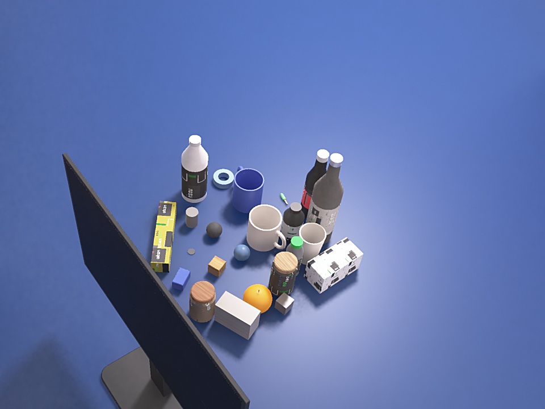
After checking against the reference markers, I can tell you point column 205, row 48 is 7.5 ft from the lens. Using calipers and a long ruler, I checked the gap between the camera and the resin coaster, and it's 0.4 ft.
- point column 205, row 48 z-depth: 7.5 ft
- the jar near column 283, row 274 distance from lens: 5.3 ft
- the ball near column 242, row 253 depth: 5.6 ft
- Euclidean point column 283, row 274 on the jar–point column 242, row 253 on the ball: 0.5 ft
